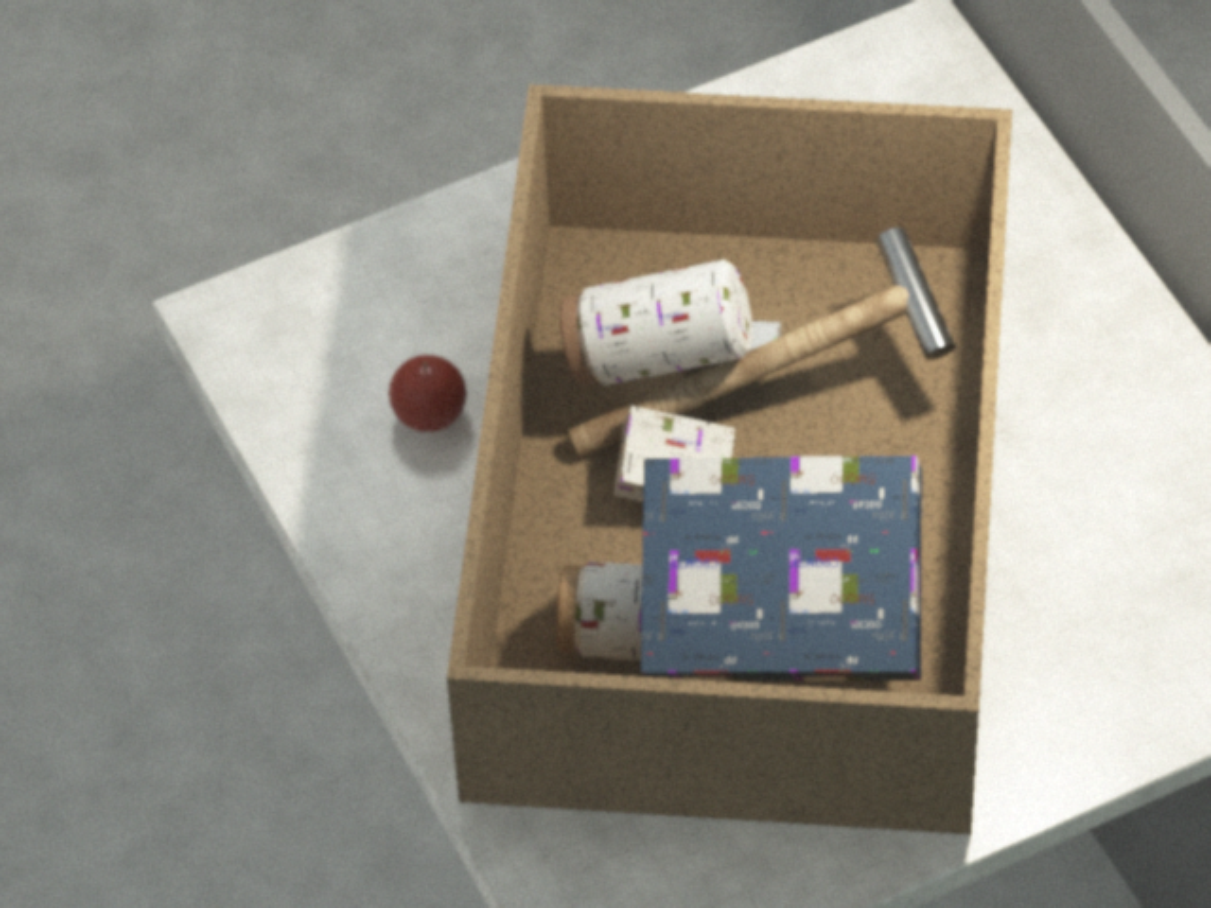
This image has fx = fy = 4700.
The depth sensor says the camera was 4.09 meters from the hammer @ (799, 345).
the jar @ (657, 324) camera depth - 4.04 meters
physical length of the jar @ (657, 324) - 0.16 meters
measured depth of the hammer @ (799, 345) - 4.09 meters
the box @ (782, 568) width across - 0.23 meters
